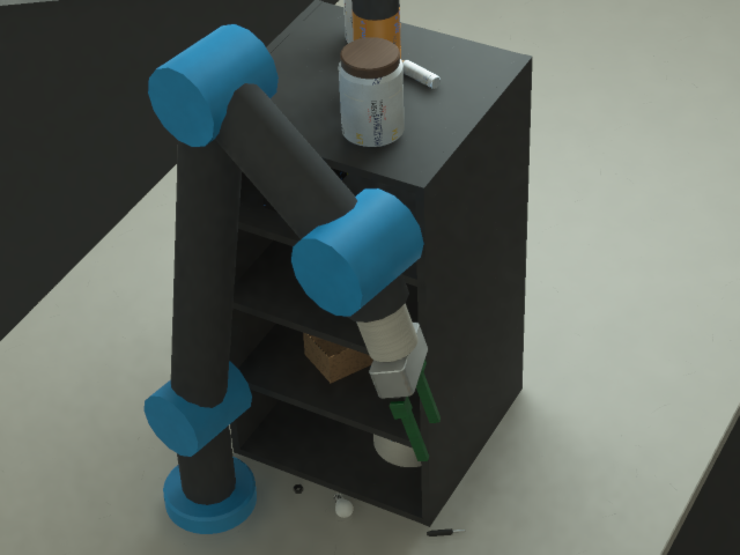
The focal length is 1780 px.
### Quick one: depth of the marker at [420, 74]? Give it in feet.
7.5 feet

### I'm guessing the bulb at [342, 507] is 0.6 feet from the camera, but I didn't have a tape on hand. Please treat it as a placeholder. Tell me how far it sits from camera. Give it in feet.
8.3 feet

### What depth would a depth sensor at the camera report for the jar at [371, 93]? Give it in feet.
7 feet

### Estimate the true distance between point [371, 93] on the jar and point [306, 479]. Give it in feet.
2.3 feet

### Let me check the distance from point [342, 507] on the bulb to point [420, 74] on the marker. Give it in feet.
2.1 feet

